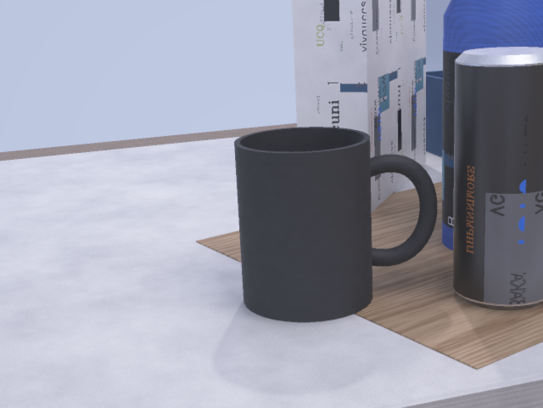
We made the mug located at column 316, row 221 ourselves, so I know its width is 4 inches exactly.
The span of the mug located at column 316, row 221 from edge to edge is 4 inches.
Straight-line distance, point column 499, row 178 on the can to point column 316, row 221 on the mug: 3 inches.
